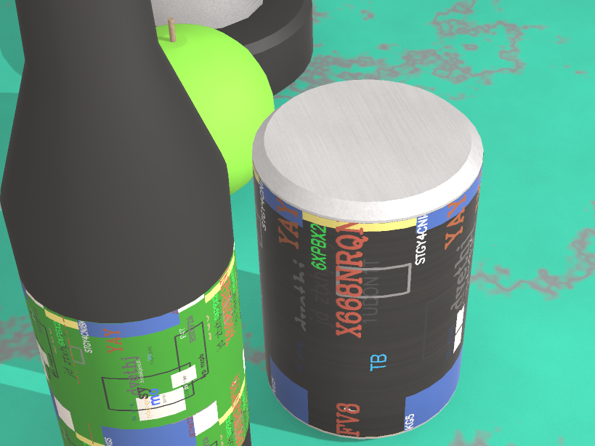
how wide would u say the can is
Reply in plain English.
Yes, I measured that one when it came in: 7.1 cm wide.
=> Width-wise, the can comes in at 7.1 cm.
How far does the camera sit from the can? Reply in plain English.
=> Seen from the camera, the can lies at a depth of 34.5 cm.
